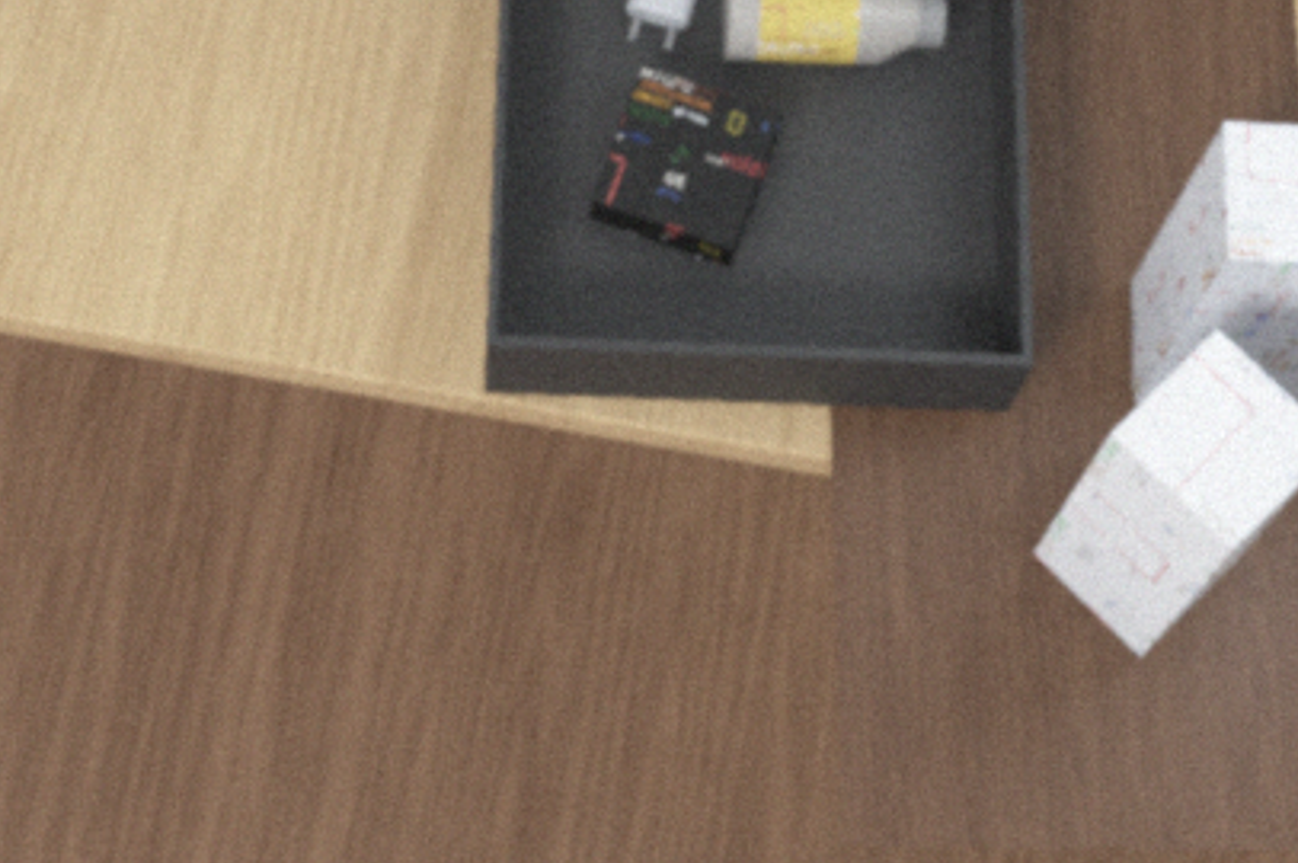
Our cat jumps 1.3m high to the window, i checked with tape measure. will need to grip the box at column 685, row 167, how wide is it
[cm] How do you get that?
Distance from the camera: about 165.6 cm
Endpoints: (616, 141), (755, 190)
Apparent span = sqrt((755 - 616)^2 + (190 - 141)^2) = 147 px
Focal length: about 3320 px
Physical span = distance from the camera * apparent span / focal length = 165.6 * 147 / 3320 = 7.3 cm
